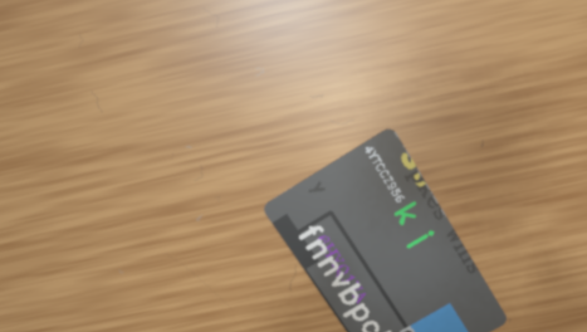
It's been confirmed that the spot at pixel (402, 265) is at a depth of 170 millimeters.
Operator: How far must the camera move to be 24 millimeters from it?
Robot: 146 millimeters.
